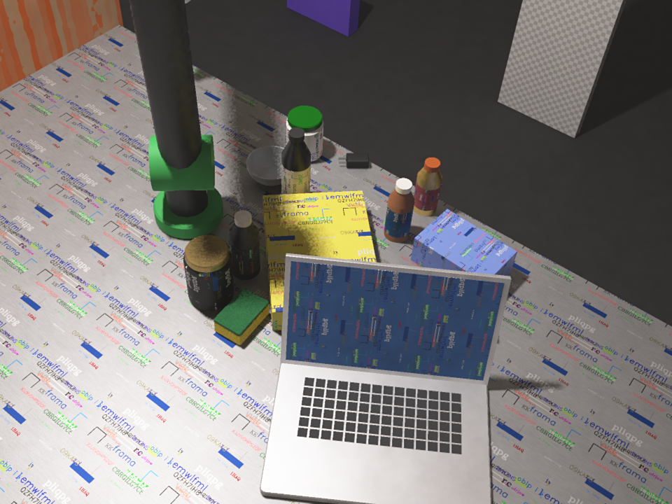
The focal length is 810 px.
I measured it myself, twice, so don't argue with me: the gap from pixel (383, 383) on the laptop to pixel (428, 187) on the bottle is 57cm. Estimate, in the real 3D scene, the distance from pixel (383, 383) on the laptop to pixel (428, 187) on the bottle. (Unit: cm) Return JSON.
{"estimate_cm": 57}
